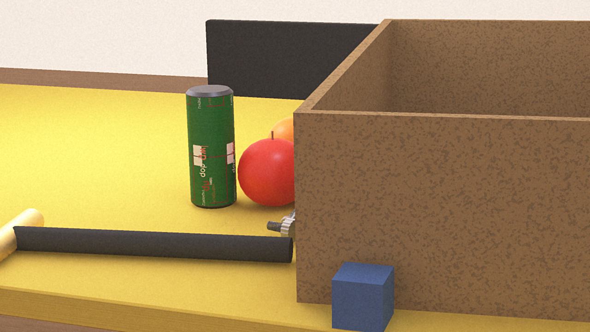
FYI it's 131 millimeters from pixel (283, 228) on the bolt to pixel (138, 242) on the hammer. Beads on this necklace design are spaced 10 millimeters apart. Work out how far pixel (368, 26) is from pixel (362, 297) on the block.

Roughly 1603 millimeters.

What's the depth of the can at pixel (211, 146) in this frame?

Roughly 1005 millimeters.

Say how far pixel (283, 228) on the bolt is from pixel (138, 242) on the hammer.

131 millimeters.

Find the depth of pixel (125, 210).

Roughly 1028 millimeters.

